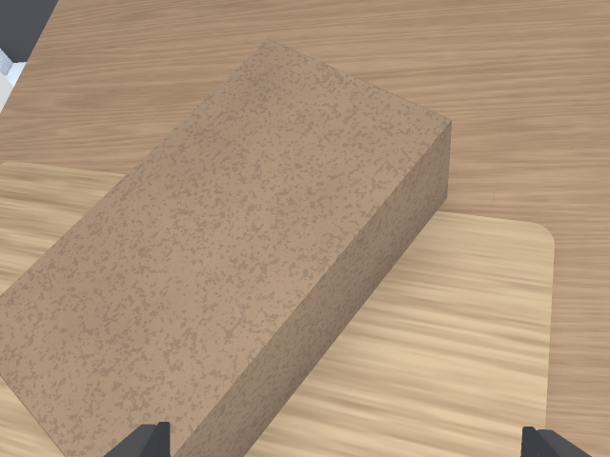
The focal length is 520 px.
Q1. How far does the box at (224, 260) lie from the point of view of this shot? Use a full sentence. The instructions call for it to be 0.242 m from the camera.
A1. The z-distance from the camera to the box at (224, 260) is 0.278 m.

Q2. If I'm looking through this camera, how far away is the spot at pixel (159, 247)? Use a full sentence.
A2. The range from the camera to the spot at pixel (159, 247) is 0.291 m.

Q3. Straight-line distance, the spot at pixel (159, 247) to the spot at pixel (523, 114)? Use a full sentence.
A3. A string stretched from the spot at pixel (159, 247) to the spot at pixel (523, 114) would measure 0.279 m.

